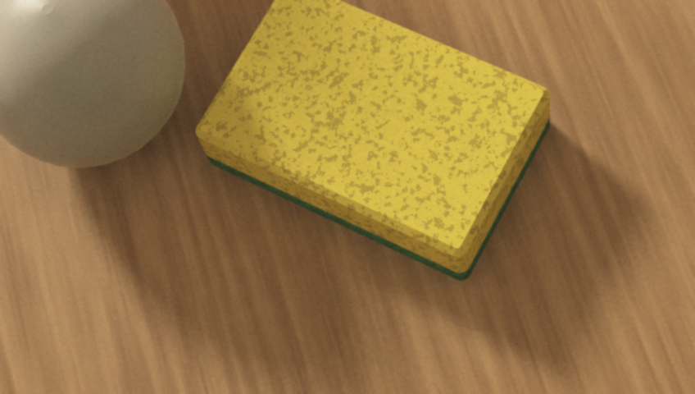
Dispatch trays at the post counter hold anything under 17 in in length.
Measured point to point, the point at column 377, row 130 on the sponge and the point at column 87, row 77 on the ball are 3.5 in apart.
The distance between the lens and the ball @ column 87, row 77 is 18.2 in.
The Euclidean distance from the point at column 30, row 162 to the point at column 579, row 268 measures 7.2 in.
